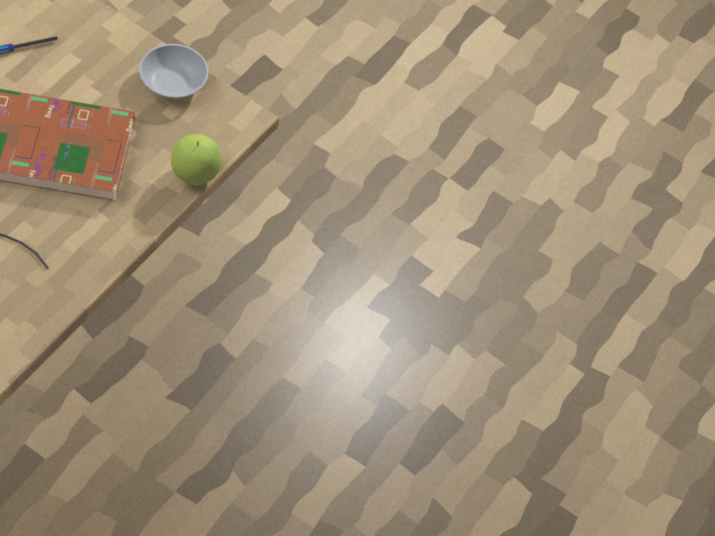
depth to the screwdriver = 2.17 metres
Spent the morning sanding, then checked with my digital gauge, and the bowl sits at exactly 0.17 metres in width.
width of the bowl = 0.17 metres
